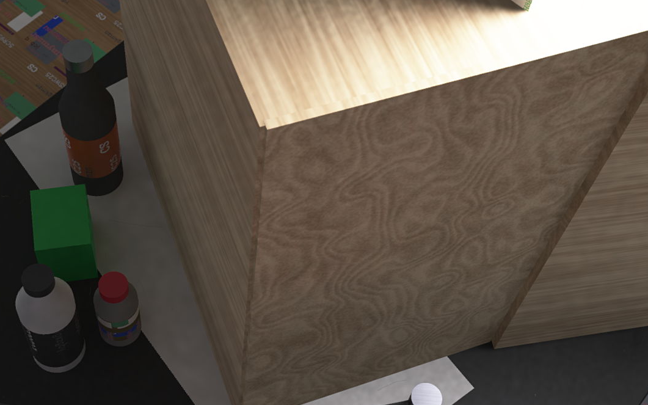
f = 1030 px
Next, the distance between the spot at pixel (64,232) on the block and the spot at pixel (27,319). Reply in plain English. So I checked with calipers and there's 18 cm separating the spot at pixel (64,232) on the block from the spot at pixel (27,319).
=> Straight line: 18 cm.
